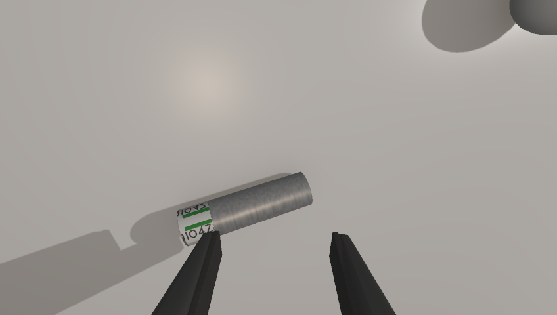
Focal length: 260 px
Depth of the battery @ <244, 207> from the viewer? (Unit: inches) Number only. 4.9
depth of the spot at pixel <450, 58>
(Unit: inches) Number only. 5.9
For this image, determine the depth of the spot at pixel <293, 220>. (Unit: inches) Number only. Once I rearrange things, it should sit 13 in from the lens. 6.1
